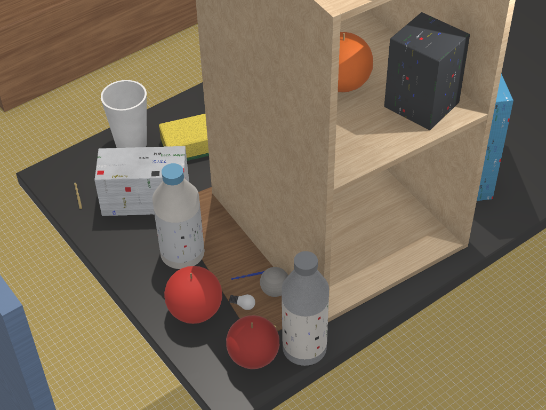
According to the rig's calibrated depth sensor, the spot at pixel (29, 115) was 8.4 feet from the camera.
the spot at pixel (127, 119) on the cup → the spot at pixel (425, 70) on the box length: 1.6 feet.
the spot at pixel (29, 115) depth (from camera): 8.4 feet.
